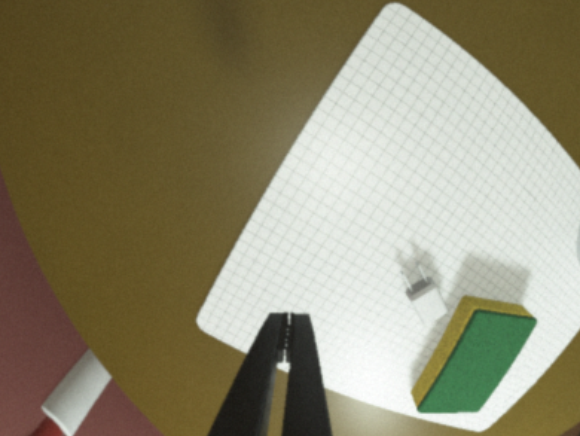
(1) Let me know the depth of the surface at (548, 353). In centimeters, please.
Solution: 23.8 cm
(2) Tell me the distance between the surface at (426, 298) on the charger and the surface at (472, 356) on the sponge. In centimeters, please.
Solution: 7.3 cm
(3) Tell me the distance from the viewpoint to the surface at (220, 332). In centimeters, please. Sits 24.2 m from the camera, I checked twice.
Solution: I think there's been a mix-up: it looks like 24.2 cm, not 24.2 m.
